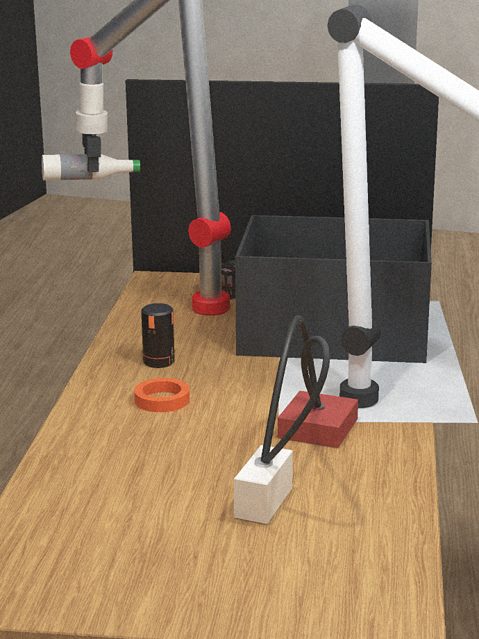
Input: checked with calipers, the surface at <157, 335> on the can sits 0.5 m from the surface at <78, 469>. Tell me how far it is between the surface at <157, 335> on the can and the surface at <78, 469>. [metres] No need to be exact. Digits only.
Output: 0.5
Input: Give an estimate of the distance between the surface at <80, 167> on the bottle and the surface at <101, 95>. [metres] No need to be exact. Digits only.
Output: 0.2
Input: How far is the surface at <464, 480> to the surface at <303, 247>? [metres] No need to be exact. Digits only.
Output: 1.2
